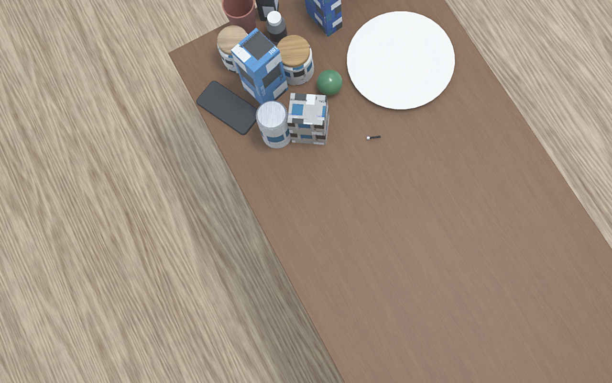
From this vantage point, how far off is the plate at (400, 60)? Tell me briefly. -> Somewhere near 1.83 m.
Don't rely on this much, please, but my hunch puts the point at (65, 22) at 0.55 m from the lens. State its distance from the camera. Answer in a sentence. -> It's 2.63 m away.
